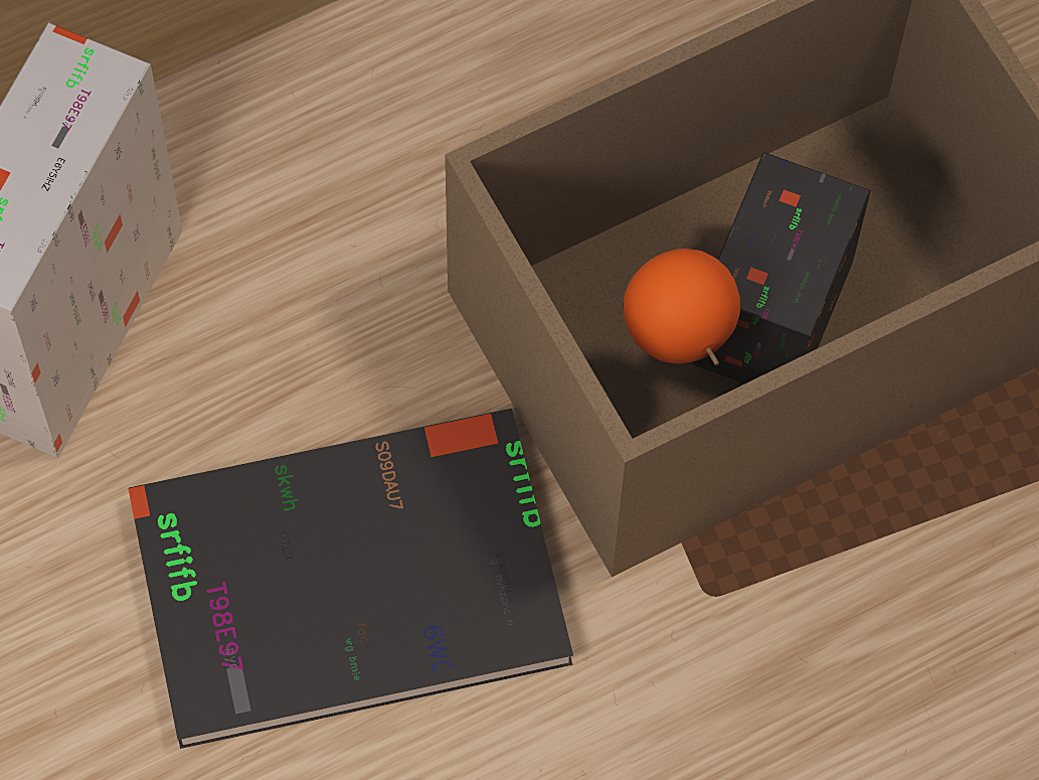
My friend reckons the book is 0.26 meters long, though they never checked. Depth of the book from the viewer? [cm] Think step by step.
True span ≈ 22.1 cm
Opposite edges: (153, 618), (543, 535)
Span in pixels = √((543 − 153)² + (618 − 535)²) = 399 px
Focal length ≈ 3200 px
Distance = focal length × true span ÷ span in pixels = 3200 × 22.1 ÷ 399 = 177.2 cm
